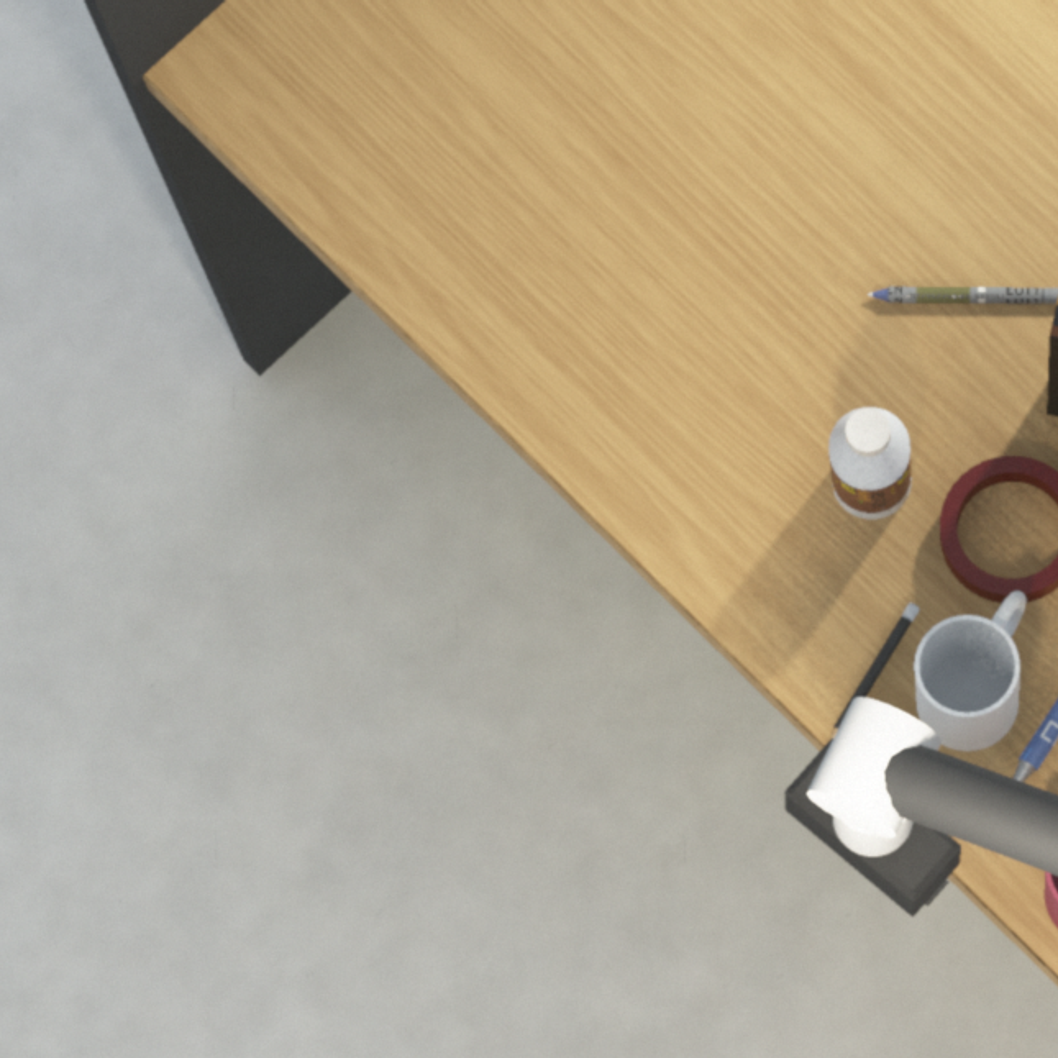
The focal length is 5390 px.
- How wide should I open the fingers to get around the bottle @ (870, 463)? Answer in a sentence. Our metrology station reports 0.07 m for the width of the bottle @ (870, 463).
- It's 0.07 m, as stated.
